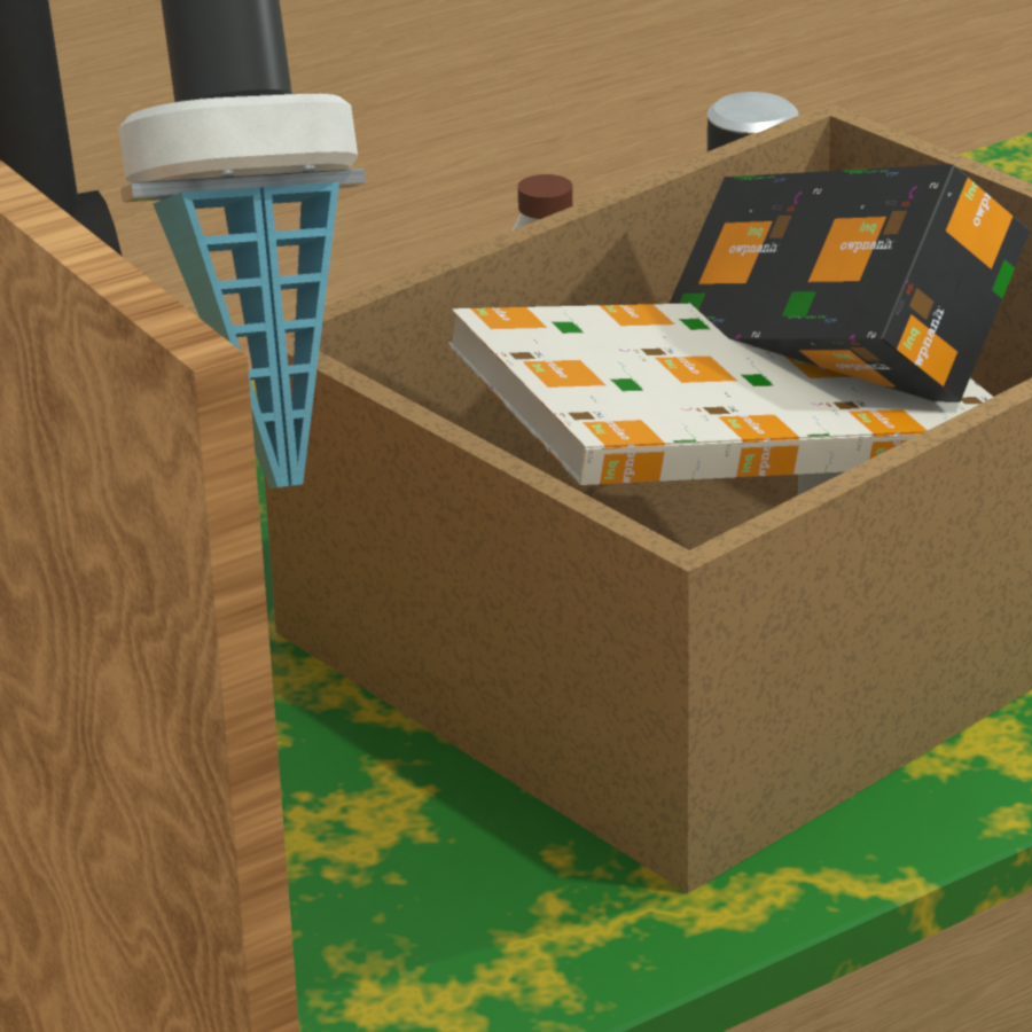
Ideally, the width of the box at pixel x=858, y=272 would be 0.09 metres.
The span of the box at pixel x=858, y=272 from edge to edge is 0.1 metres.
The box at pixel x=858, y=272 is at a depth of 1.55 metres.
